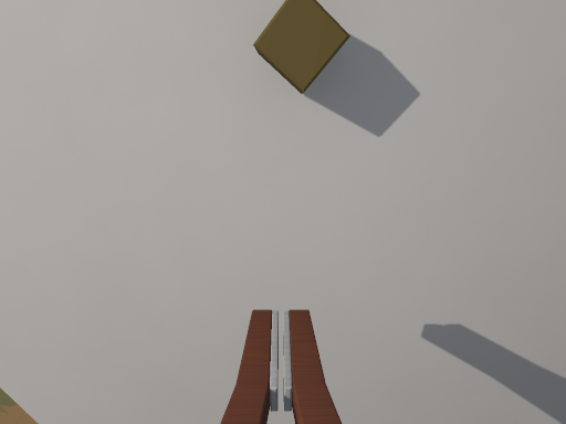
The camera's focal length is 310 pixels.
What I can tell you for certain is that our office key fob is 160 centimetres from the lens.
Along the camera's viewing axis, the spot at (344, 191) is 16 centimetres out.
